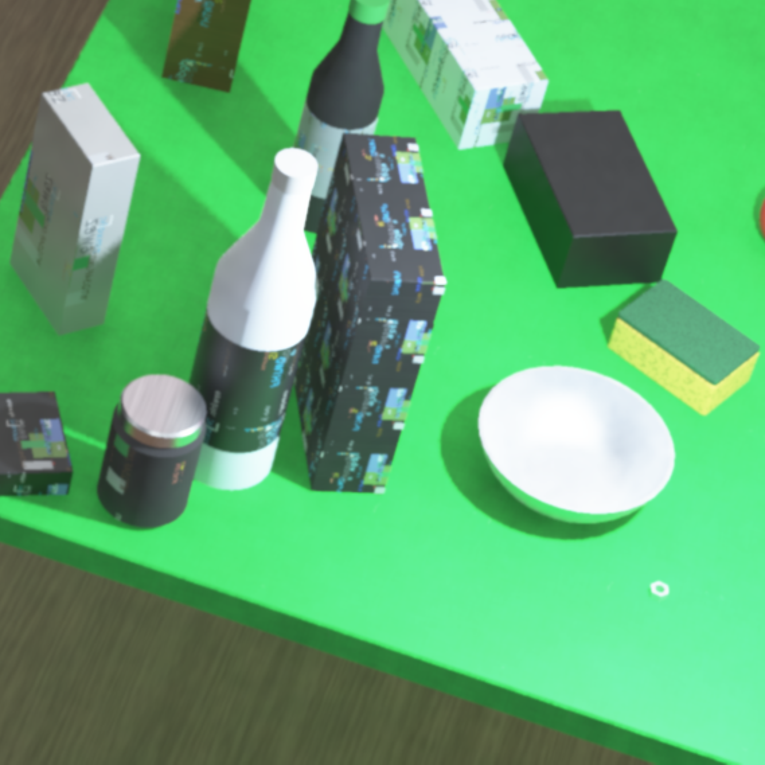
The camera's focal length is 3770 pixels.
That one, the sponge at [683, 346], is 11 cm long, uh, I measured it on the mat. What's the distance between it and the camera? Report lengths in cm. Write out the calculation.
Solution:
Real size = 11.0 cm (given)
Endpoints: (626, 306), (740, 386)
Size in pixels = √((740 - 626)² + (386 - 306)²) = 139 px
Distance from the camera = focal length · real size / size in pixels = 3770 · 11.0 / 139 = 298.3 cm
